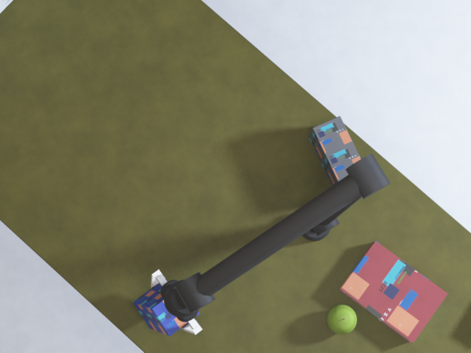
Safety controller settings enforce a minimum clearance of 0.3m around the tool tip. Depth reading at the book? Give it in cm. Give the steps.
Real size ≈ 18.9 cm
Edge pixels: (356, 265), (429, 318)
Size in the image = √((429 − 356)² + (318 − 265)²) = 90 px
Focal length ≈ 1070 px
Distance = focal length × real size ÷ size in the image = 1070 × 18.9 ÷ 90 = 224.7 cm
